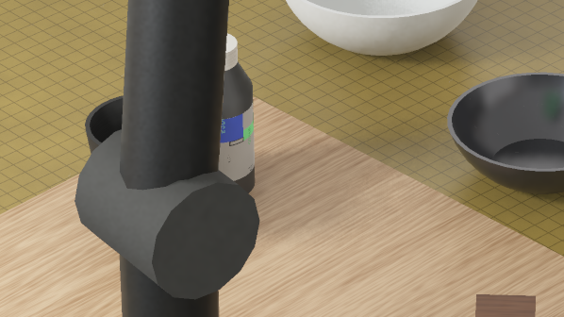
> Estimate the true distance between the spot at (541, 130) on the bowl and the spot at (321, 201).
0.5 ft
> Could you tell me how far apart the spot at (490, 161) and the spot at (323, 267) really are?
0.4 ft
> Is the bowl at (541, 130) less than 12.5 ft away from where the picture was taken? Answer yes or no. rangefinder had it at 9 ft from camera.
yes
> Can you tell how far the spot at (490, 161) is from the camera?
8.7 ft
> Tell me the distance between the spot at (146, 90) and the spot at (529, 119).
1.7 ft
